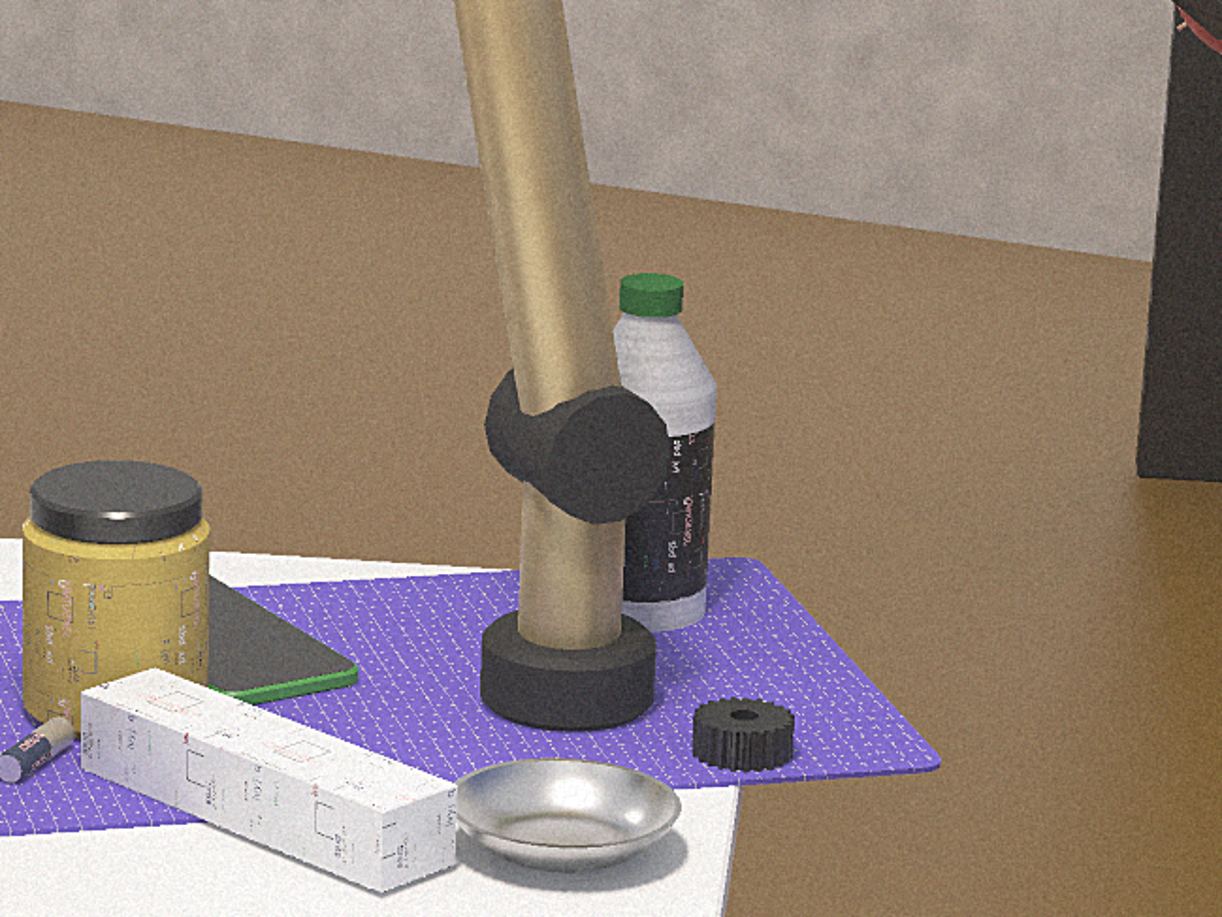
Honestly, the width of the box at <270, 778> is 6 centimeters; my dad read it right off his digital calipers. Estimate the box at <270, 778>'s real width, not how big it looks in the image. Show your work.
Physical span ~ 6.0 cm, as given
So the width is 6.0 cm.
